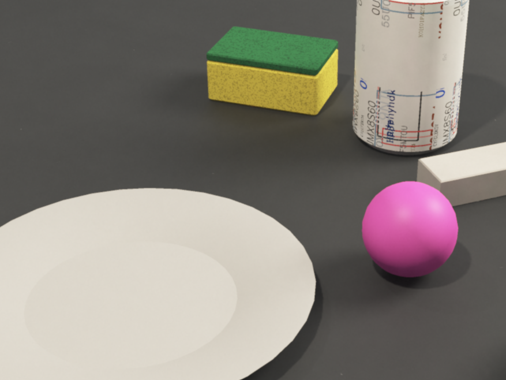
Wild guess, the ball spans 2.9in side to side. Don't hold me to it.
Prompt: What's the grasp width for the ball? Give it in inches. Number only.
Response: 2.2

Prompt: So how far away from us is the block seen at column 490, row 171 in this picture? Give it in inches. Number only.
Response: 27.4

